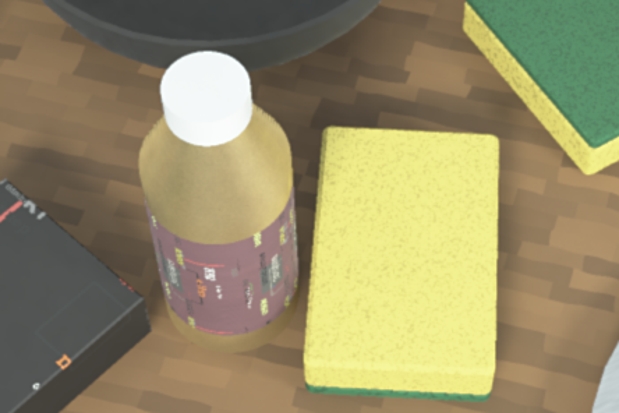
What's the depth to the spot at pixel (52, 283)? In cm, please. 63.6 cm
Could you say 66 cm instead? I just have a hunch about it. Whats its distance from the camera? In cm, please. 63.6 cm
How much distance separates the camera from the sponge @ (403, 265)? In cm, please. 63.9 cm
